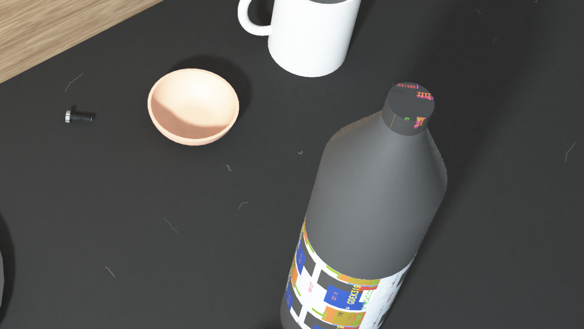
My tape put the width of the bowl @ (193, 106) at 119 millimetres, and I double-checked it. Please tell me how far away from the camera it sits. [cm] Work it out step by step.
Real size ≈ 11.9 cm (your figure)
Opposite edges: (147, 107), (238, 107)
Apparent size = 238 − 147 = 91 px
Focal length ≈ 990 px
Distance = focal length × real size / apparent size = 990 × 11.9 / 91 = 129.5 cm
